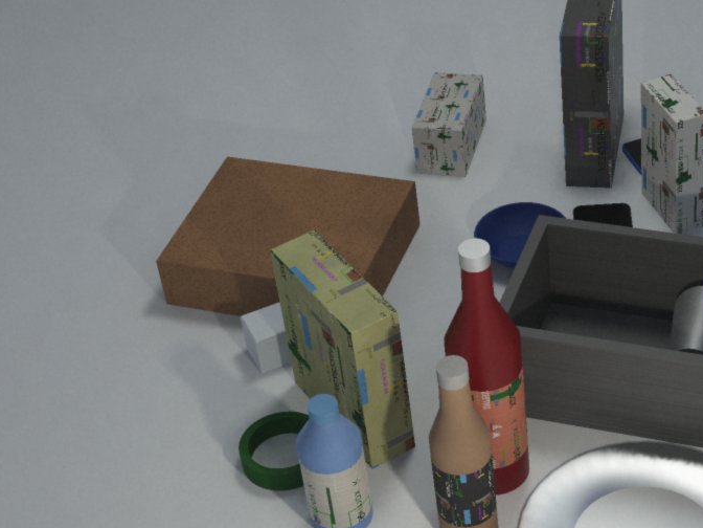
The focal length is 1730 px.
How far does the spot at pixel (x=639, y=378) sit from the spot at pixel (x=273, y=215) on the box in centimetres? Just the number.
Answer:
53
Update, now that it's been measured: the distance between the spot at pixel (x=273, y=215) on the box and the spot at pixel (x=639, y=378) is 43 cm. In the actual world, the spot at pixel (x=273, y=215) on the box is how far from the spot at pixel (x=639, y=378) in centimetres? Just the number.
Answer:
43
